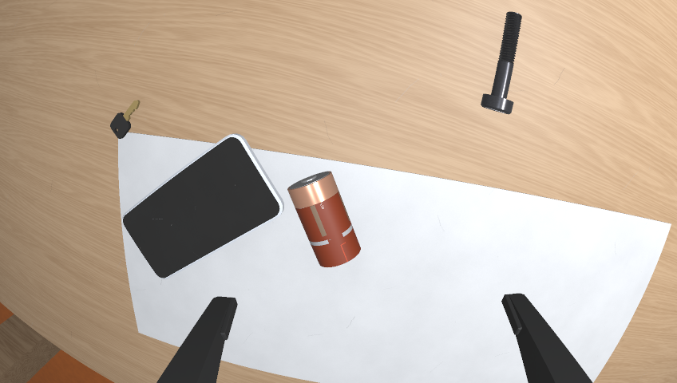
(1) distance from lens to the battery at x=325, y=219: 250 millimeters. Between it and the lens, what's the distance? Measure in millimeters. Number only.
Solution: 250
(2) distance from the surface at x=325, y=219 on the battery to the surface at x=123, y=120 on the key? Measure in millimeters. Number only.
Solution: 218
